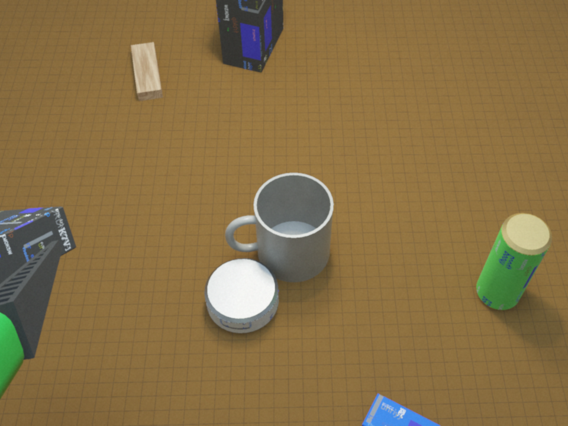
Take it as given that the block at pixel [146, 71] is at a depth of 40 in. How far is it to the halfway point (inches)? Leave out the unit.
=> 20
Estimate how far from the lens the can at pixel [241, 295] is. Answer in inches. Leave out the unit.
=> 30.8
